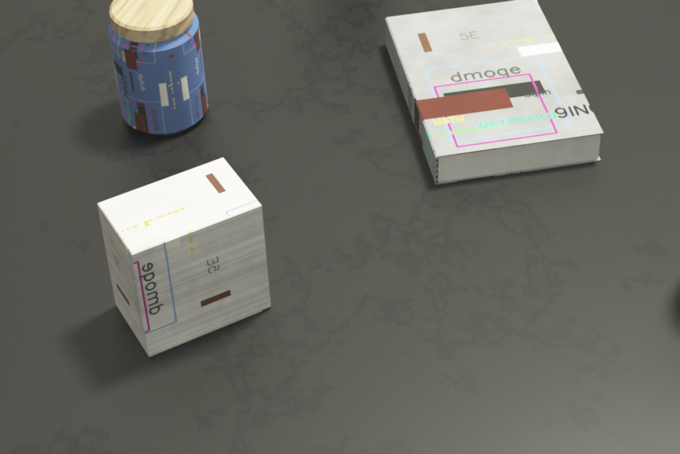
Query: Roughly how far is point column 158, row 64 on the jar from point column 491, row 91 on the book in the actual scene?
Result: approx. 268 mm
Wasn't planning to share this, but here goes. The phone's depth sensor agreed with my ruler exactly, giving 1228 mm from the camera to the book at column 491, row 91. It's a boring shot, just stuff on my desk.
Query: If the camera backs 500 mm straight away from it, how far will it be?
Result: 1728 mm
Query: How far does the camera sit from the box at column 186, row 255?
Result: approx. 1018 mm
